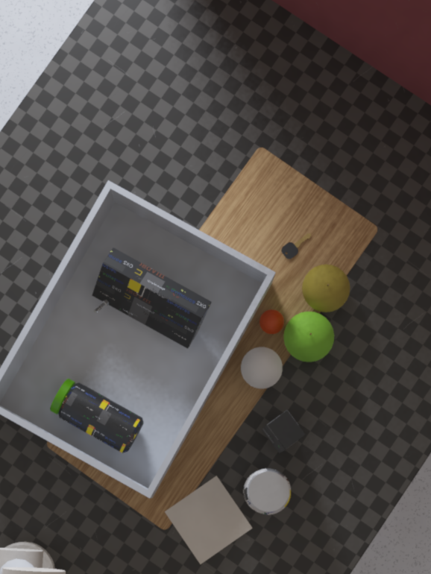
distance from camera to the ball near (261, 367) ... 243 cm
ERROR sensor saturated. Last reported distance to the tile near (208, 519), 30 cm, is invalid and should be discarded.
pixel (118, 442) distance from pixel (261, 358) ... 26 cm
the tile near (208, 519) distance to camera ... 246 cm
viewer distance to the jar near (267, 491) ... 235 cm
